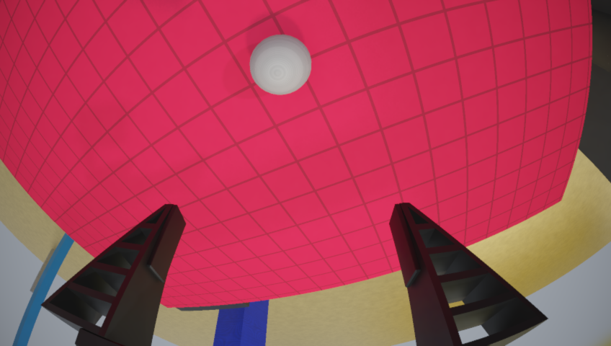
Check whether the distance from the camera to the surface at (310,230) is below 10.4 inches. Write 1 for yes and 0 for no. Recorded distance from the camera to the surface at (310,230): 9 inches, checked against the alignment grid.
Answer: 1
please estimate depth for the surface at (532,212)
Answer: 8.9 inches.
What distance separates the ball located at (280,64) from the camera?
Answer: That's 4.3 inches.
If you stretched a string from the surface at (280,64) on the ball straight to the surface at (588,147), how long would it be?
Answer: I get 18.2 inches.
